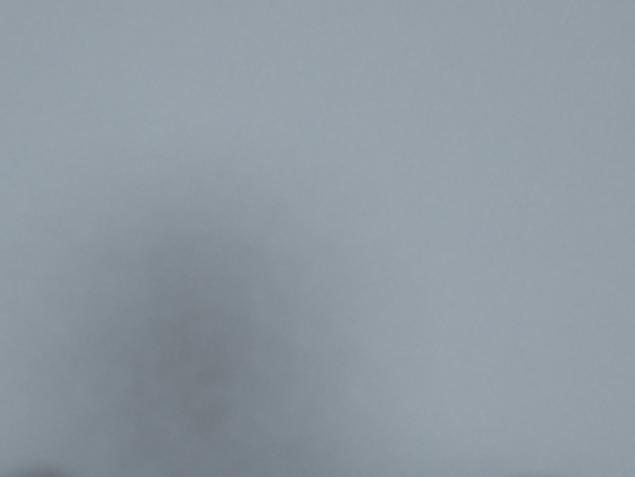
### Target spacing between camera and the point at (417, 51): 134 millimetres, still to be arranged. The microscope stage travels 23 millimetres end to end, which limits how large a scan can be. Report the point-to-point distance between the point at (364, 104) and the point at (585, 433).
75 millimetres

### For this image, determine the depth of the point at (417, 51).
149 millimetres

